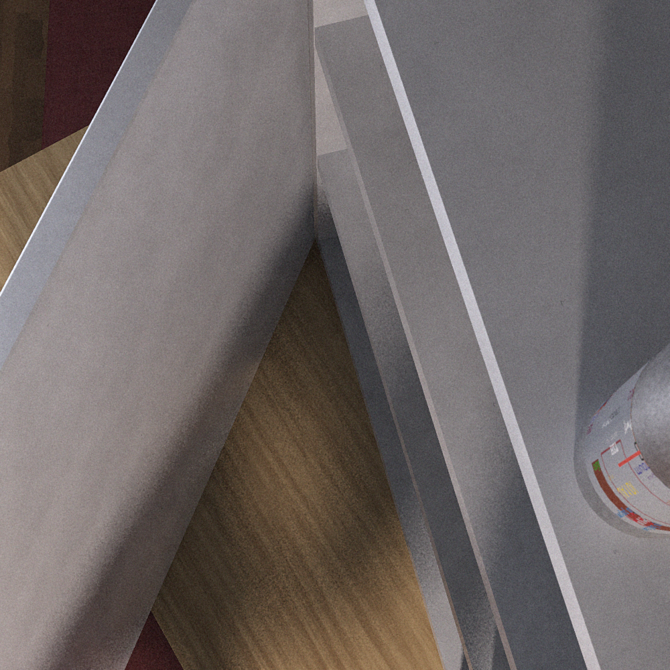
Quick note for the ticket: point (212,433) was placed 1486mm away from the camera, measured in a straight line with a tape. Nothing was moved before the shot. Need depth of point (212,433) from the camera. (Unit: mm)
The stated value is 1486mm.
